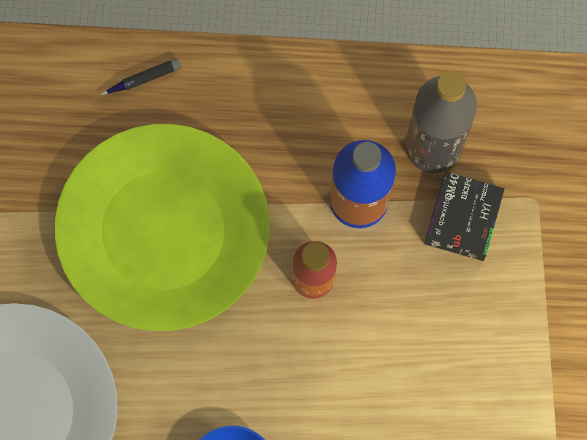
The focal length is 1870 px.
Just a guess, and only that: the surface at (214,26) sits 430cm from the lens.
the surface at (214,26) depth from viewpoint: 314cm
